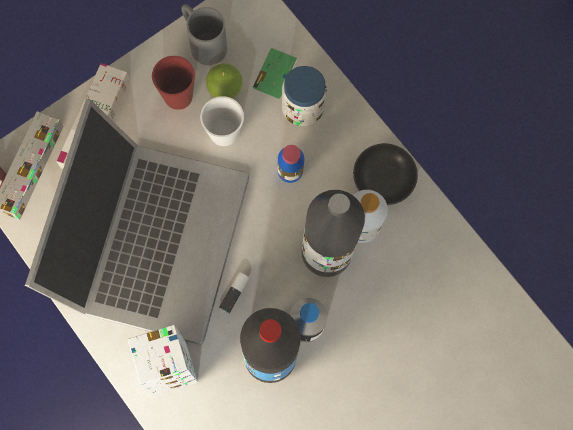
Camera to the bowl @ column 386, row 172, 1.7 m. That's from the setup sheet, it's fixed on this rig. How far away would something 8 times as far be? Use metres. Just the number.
13.6
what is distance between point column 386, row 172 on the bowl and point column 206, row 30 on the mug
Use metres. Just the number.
0.42
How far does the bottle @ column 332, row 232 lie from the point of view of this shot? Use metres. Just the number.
1.41
